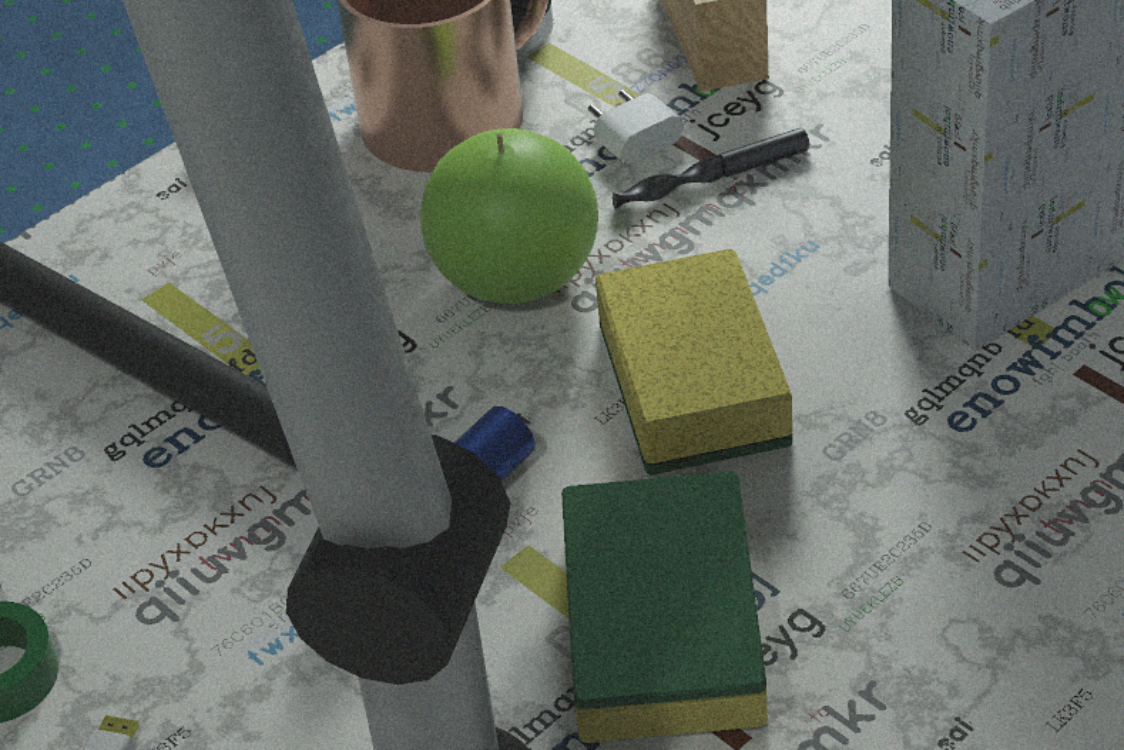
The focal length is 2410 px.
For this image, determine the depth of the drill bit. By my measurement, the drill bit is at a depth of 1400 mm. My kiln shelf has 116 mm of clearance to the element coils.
1400 mm

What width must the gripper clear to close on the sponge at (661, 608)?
Approximately 87 mm

